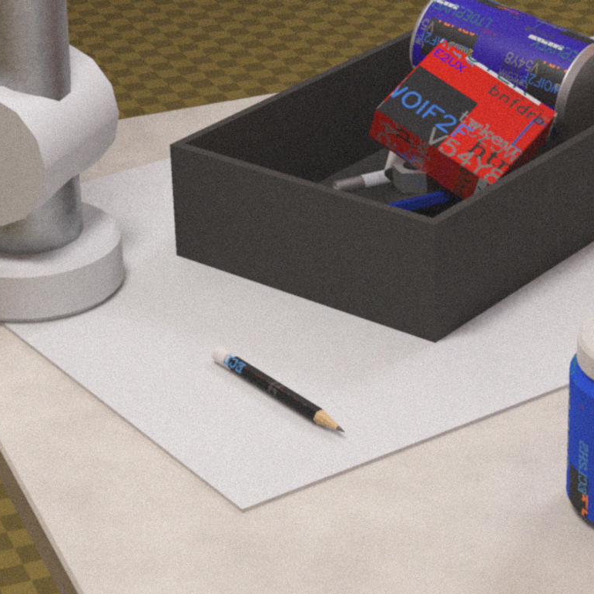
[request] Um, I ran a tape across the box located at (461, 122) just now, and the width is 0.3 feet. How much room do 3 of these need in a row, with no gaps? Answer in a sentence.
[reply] That comes to 0.9 feet.
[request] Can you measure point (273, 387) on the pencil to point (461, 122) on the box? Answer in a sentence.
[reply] From point (273, 387) on the pencil to point (461, 122) on the box it is 0.8 feet.
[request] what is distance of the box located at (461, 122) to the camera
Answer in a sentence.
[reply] The box located at (461, 122) has a depth from the camera of 4.6 feet.
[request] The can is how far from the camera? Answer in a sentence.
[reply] In camera coordinates, the can has a depth of 4.8 feet.
